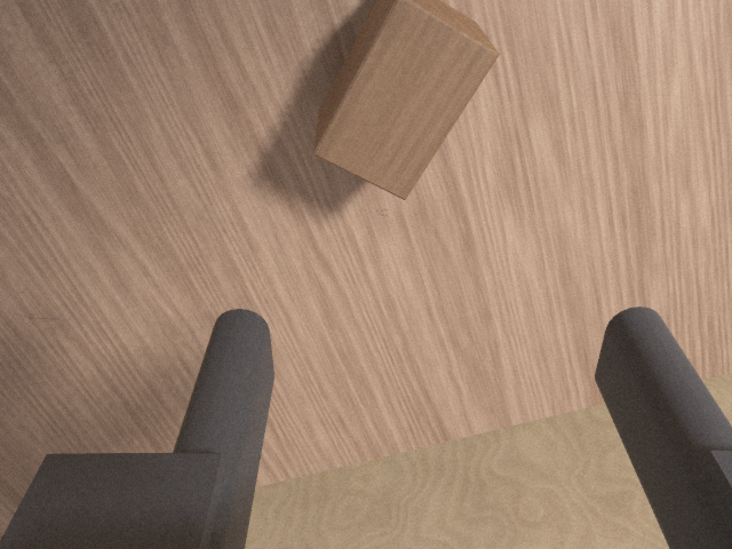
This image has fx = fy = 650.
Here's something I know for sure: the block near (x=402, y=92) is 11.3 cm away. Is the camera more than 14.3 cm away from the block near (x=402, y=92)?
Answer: No.
